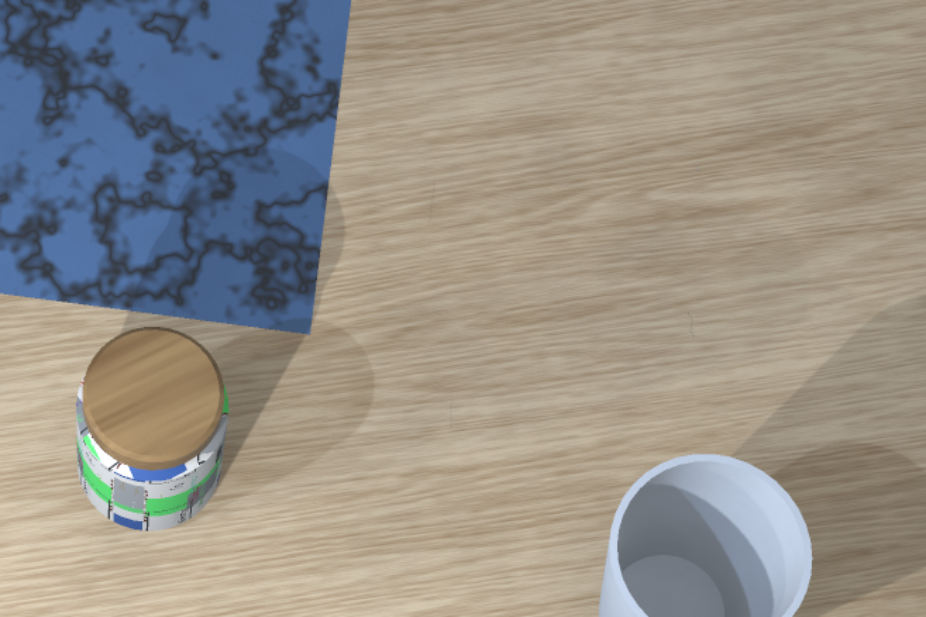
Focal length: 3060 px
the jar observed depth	1180 mm
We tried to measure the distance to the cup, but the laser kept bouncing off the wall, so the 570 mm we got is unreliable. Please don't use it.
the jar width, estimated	59 mm
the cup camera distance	1268 mm
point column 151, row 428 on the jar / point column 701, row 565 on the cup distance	249 mm
